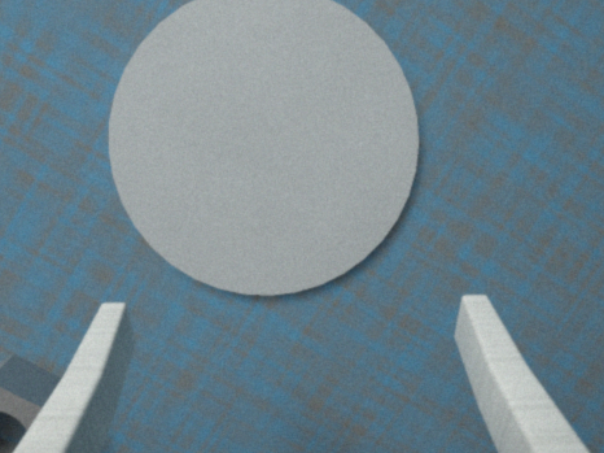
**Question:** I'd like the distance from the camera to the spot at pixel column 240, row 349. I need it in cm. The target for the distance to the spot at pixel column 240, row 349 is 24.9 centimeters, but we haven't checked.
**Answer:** ~20.9 centimeters.

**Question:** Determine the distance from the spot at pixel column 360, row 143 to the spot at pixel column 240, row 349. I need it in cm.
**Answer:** ~8.6 centimeters.

